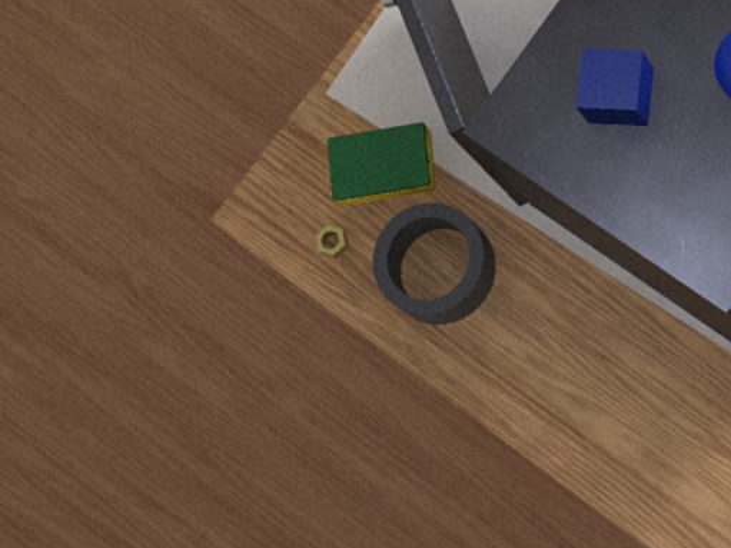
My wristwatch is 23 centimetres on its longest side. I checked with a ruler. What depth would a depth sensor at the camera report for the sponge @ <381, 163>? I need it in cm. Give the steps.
Real size ≈ 9.6 cm
Edges: (331, 172), (432, 155)
Size in the image = sqrt((432 - 331)^2 + (172 - 155)^2) = 102 px
Focal length ≈ 2840 px
Distance from the camera = focal length * real size / size in the image = 2840 * 9.6 / 102 = 267.3 cm
